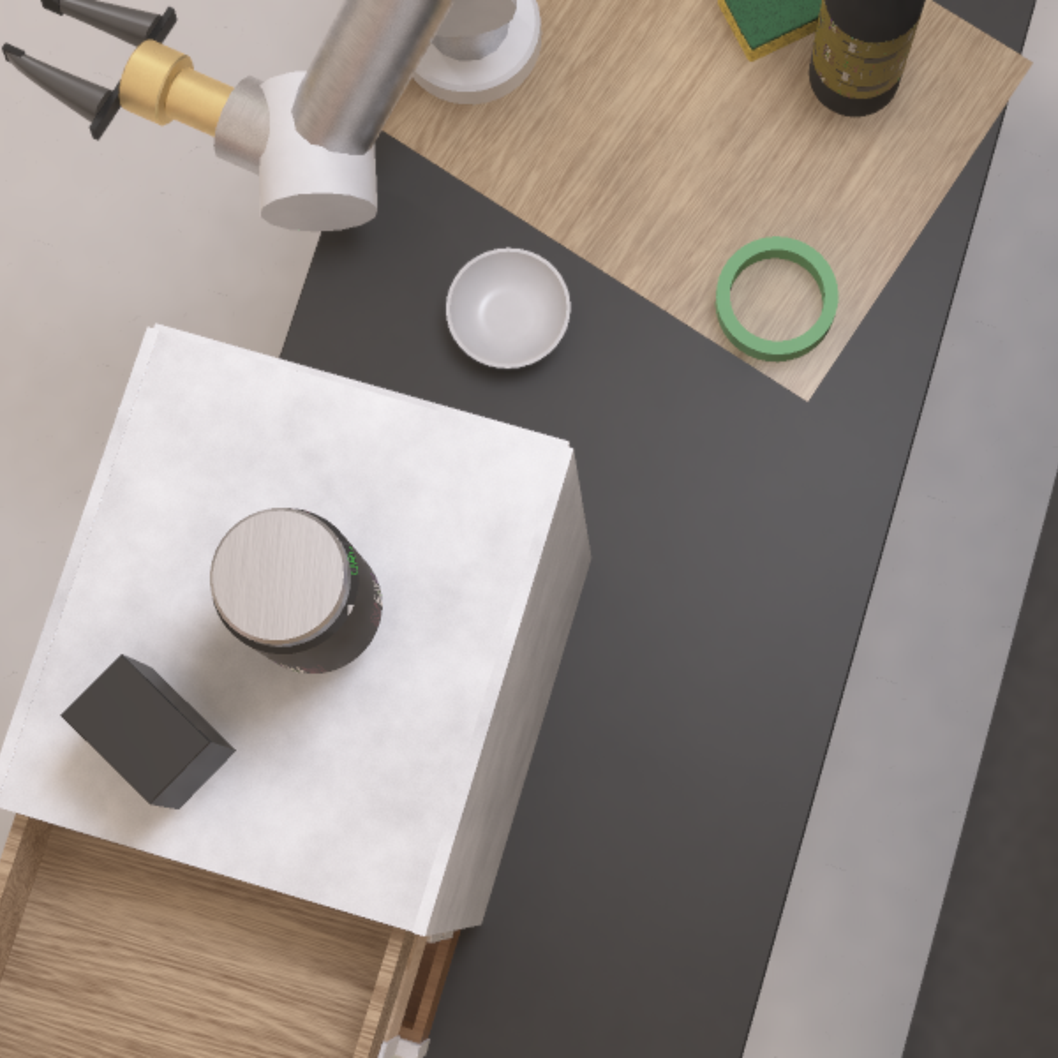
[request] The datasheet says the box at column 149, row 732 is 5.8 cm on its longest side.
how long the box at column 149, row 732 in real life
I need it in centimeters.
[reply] 5.8 cm.
